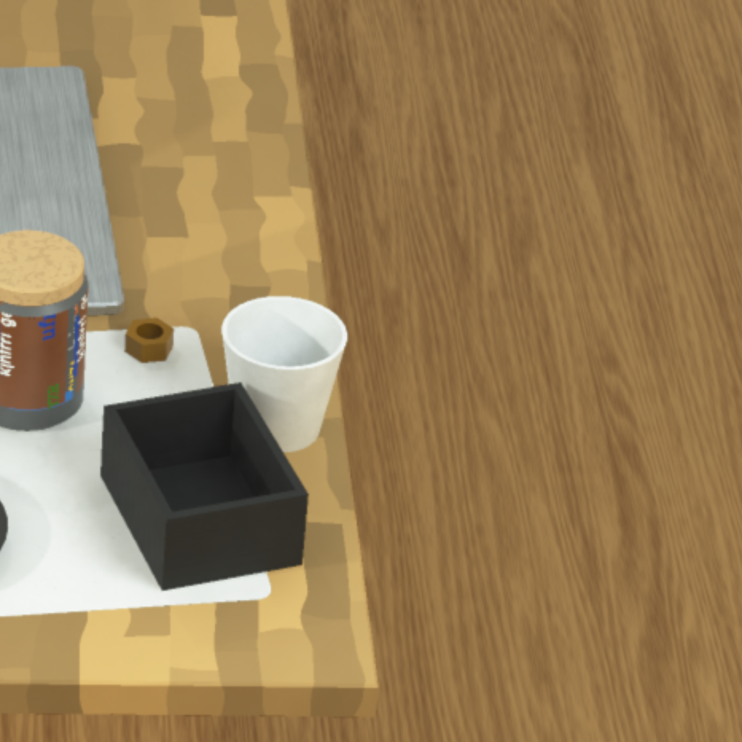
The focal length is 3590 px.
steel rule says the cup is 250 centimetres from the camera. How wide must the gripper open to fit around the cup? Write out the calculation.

Distance = 250.0 cm (given)
Edges: (225, 355), (332, 386)
Span in pixels = sqrt((332 - 225)**2 + (386 - 355)**2) = 111 px
Real span = distance * span in pixels / focal length = 250.0 * 111 / 3590 = 7.7 cm
